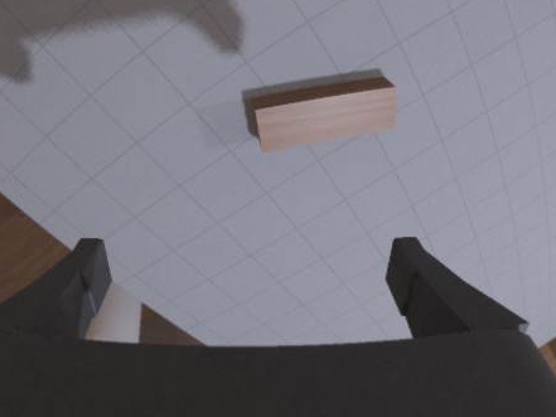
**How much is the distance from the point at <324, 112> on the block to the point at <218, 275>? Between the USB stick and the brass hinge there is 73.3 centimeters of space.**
16 centimeters

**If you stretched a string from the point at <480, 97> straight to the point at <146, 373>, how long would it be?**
27.9 centimeters

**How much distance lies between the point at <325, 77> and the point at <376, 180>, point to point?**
9 centimeters

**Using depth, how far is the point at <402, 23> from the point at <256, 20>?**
8.8 centimeters

